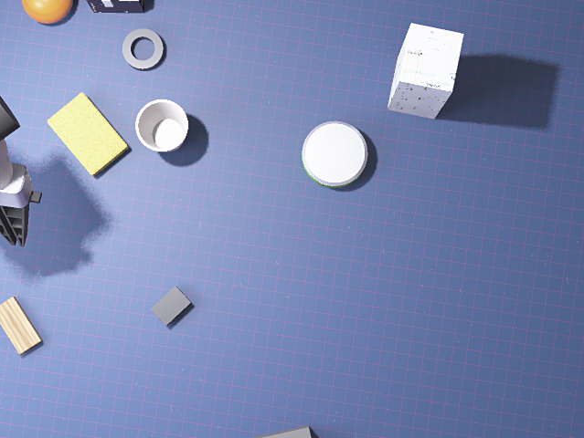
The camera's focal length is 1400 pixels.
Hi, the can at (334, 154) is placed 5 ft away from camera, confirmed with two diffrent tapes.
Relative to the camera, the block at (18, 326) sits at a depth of 5 ft.
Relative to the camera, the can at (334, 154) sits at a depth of 5 ft.
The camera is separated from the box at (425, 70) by 4.5 ft.
